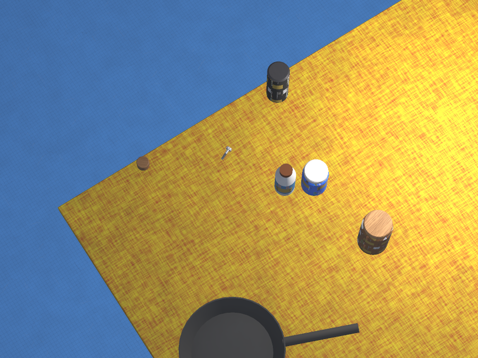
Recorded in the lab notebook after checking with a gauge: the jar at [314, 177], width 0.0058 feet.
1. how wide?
I think there's been a mix-up: it looks like 0.2 feet, not 0.0058 feet.
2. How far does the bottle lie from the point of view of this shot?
9.7 feet
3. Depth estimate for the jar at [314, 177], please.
9.6 feet
